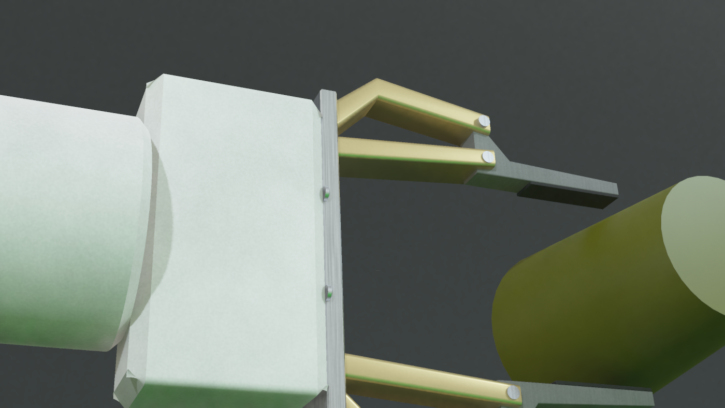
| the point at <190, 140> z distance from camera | 304 millimeters |
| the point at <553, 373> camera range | 367 millimeters |
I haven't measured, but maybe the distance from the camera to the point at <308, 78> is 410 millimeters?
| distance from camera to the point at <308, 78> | 1238 millimeters |
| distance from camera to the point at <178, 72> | 1132 millimeters |
